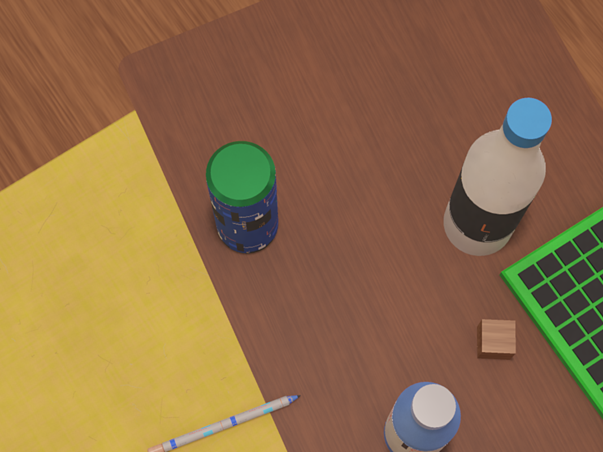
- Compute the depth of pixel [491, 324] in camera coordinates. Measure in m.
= 0.948
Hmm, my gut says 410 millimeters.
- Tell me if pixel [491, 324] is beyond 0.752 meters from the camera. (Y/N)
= Y
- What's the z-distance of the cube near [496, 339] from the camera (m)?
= 0.944
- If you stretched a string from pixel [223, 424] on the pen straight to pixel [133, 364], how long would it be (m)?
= 0.092
